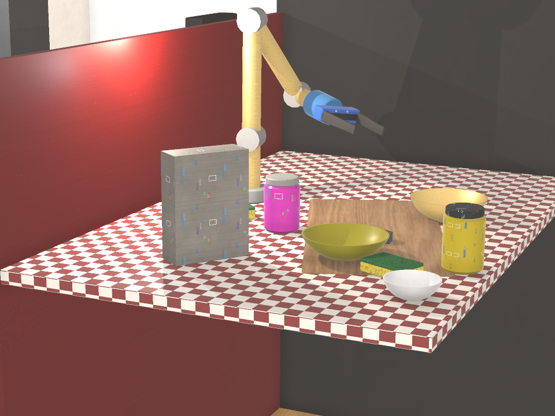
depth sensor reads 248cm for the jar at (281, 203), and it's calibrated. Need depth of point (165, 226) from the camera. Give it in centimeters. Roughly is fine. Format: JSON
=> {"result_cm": 229}
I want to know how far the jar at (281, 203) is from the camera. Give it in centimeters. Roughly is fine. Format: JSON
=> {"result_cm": 248}
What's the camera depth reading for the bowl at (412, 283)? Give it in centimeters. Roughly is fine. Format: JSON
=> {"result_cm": 213}
